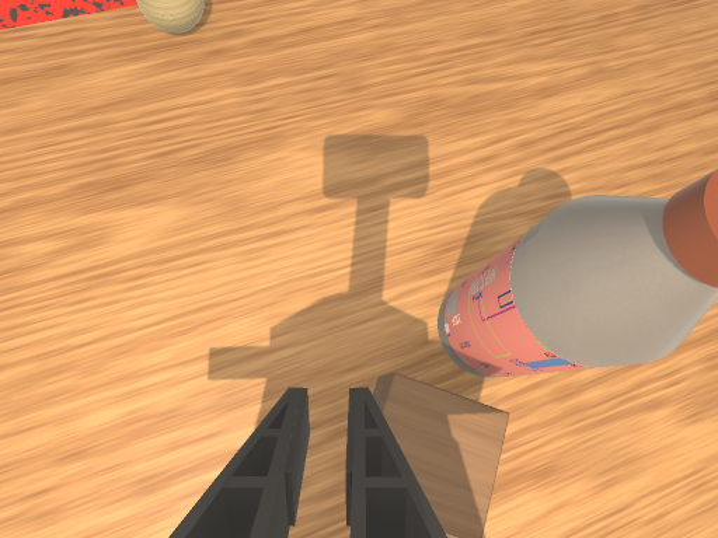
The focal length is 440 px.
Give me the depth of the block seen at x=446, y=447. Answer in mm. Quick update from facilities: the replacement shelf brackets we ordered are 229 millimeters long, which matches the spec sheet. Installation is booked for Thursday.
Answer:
195 millimeters.
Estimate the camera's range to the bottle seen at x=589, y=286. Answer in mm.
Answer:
136 millimeters.
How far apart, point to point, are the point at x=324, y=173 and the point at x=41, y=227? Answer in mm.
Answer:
175 millimeters.
